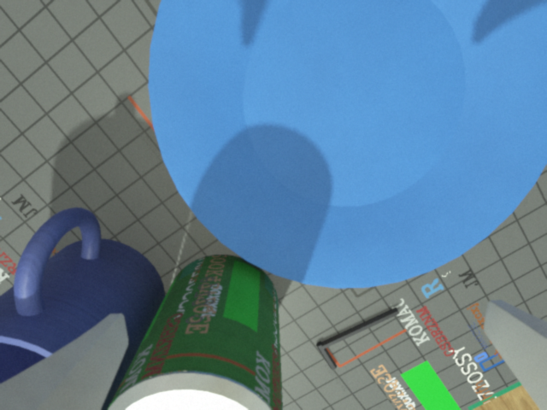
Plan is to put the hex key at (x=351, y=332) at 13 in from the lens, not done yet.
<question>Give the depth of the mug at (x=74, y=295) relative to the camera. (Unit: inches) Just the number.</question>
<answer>6.8</answer>
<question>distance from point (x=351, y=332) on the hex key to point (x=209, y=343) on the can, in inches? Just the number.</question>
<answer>5.2</answer>
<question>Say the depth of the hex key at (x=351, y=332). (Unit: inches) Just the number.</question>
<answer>9.8</answer>
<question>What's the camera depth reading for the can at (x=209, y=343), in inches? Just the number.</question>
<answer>5.9</answer>
